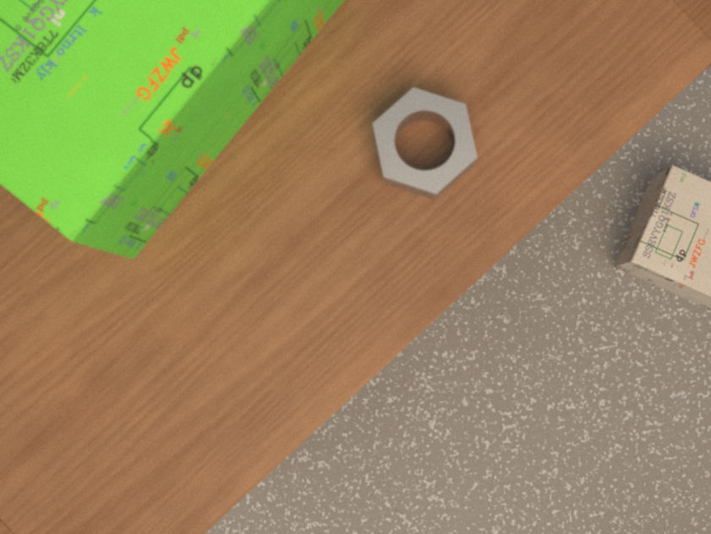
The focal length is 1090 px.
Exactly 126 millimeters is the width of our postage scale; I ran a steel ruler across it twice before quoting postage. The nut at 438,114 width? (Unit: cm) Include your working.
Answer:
Distance from the camera: about 36.3 cm
Opposite edges: (378, 153), (472, 133)
Size in the image = sqrt((472 - 378)^2 + (153 - 133)^2) = 96 px
Actual size = distance from the camera * size in the image / focal length = 36.3 * 96 / 1090 = 3.2 cm
